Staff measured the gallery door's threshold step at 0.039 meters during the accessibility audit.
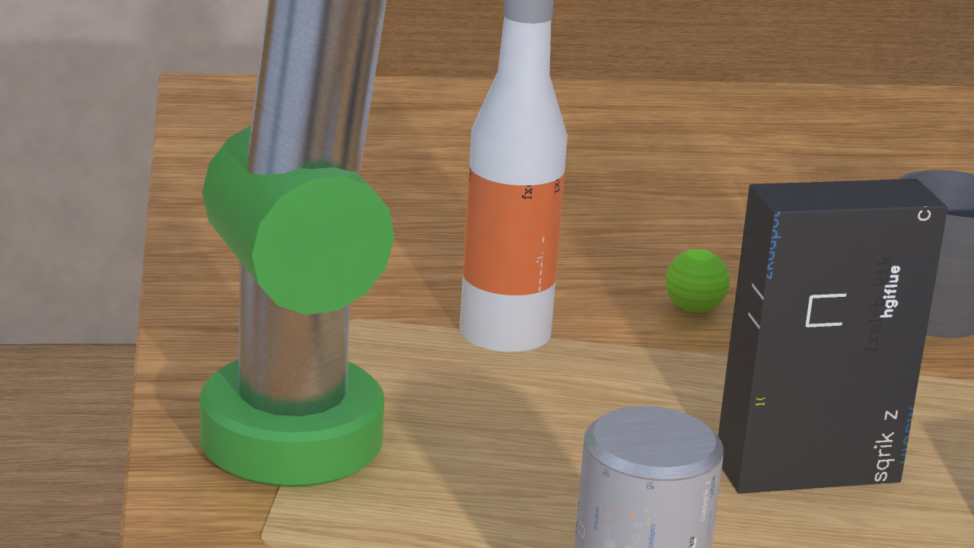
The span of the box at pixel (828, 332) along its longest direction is 0.179 meters.
